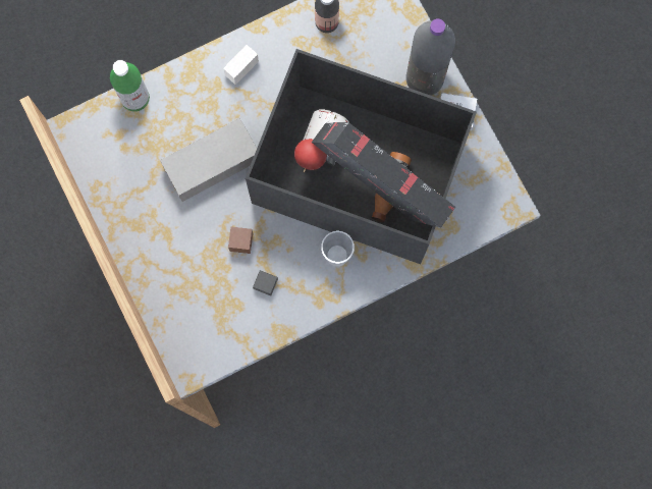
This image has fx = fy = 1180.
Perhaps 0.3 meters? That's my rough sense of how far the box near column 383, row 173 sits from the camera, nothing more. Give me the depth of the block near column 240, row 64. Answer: 2.64 meters
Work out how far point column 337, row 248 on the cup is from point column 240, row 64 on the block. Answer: 0.47 meters
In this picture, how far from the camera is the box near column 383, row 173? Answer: 2.34 meters
